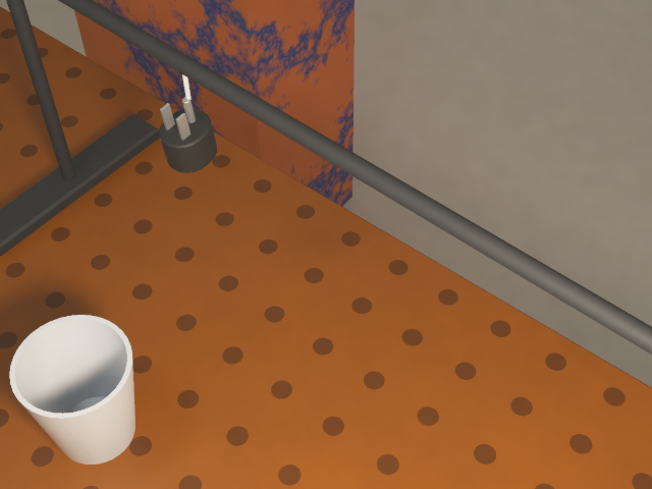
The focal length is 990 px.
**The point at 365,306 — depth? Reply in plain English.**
The camera sees the point at 365,306 at a depth of 68.8 centimeters.

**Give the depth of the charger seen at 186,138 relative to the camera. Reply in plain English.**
The distance between the lens and the charger seen at 186,138 is 56.4 centimeters.

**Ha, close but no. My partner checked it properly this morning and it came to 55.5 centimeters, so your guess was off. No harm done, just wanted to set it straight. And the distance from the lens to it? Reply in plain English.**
The distance between the lens and the charger seen at 186,138 is 55.5 centimeters.

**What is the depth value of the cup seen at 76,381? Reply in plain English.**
Seen from the camera, the cup seen at 76,381 lies at a depth of 61.5 centimeters.

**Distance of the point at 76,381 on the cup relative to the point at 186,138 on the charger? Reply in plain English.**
The 3D distance between the point at 186,138 on the charger and the point at 76,381 on the cup comes to 17.5 centimeters.

